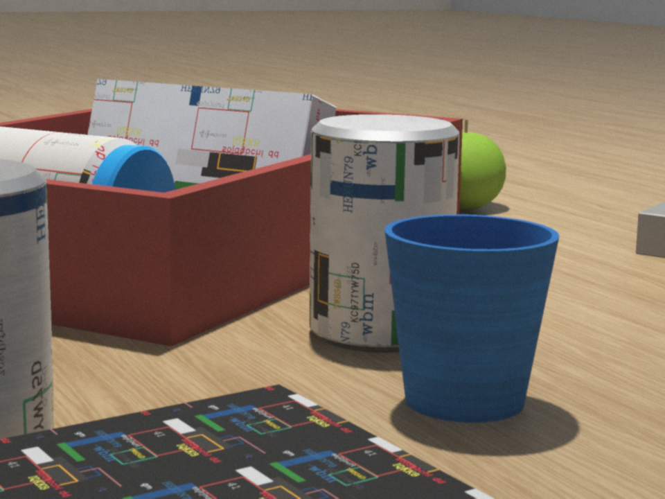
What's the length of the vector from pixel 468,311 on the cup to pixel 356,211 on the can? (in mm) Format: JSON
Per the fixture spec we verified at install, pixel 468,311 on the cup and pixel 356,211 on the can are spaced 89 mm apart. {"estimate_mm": 89}
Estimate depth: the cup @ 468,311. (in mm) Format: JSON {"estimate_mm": 410}
